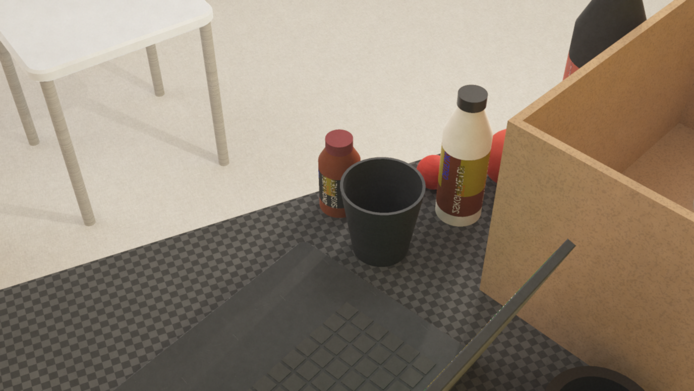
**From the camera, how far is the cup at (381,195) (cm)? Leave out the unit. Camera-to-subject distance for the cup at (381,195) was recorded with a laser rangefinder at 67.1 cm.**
67.1

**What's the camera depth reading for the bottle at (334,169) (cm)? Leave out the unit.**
66.4

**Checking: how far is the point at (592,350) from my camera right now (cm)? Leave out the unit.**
57.9

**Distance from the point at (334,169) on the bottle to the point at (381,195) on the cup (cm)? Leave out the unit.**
4.4

